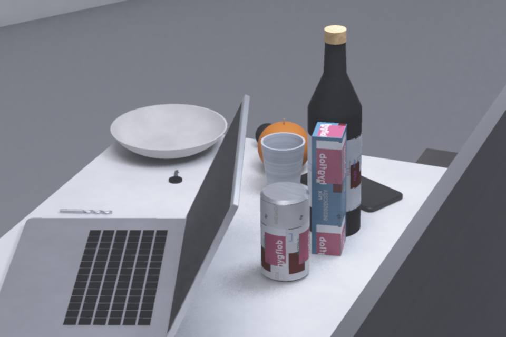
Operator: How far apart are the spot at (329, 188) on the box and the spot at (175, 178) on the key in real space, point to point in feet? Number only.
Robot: 1.2
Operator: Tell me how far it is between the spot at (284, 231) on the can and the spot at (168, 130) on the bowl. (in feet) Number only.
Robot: 1.8
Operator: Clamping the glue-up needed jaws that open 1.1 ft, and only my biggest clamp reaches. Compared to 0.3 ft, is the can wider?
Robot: No
